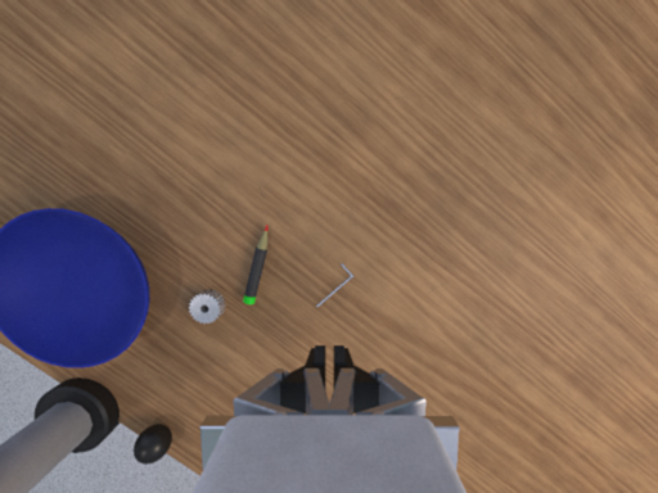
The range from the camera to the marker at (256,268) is 30.2cm.
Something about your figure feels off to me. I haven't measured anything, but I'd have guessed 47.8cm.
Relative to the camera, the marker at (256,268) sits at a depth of 30.2cm.
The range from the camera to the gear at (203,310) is 31cm.
